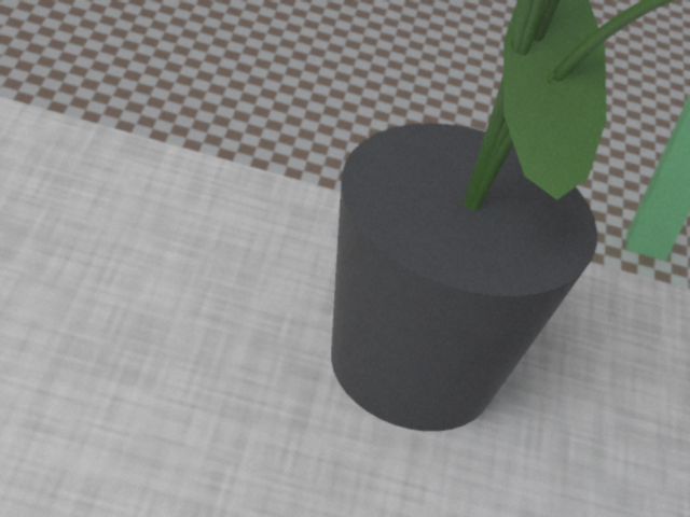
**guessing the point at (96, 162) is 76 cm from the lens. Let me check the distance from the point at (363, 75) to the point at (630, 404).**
Around 175 cm, point to point.

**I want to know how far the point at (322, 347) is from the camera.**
50.4 cm, roughly.

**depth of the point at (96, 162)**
55.2 cm.

